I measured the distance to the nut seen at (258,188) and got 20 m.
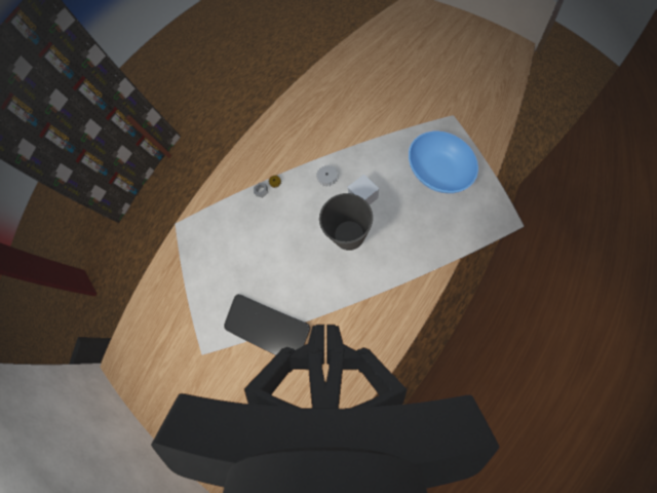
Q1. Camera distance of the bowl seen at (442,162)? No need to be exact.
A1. 19 inches, roughly.

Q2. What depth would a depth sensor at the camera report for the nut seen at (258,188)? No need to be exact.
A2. That 20 m doesn't fit this picture. I'd estimate 20 inches.

